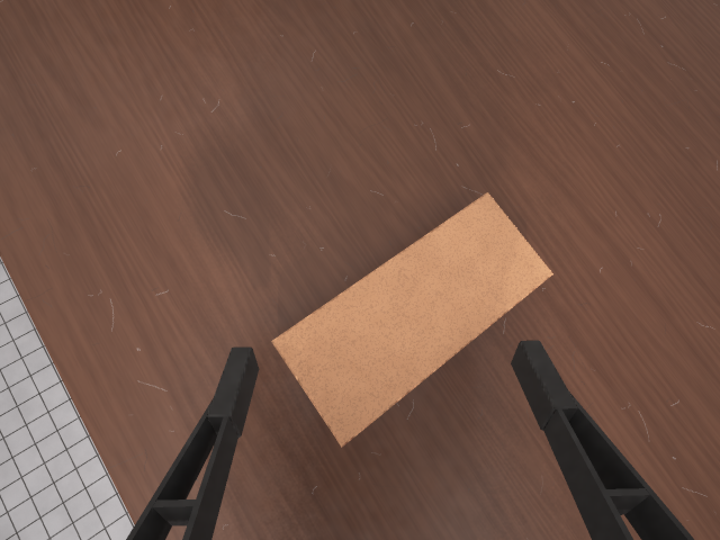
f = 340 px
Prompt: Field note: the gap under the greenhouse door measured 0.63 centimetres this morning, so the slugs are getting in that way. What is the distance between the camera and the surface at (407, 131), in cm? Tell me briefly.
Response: Close to 19.7 centimetres.

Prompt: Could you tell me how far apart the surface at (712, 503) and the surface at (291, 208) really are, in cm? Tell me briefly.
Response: About 26.1 centimetres, straight-line.

